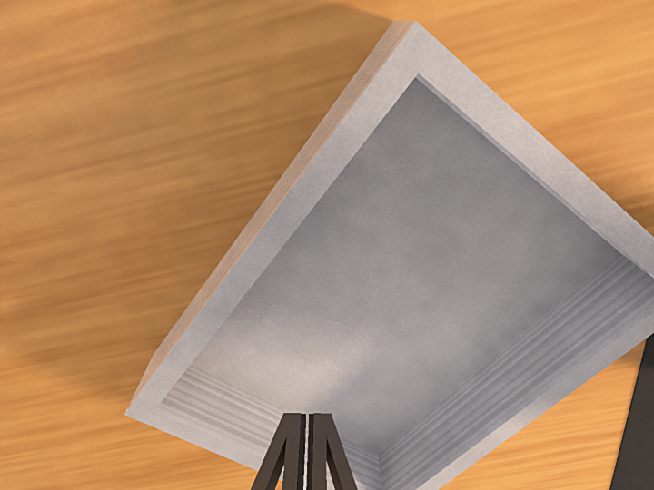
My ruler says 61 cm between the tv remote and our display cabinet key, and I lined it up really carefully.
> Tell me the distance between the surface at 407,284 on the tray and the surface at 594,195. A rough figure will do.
approx. 6 cm
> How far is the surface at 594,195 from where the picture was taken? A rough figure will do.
approx. 11 cm
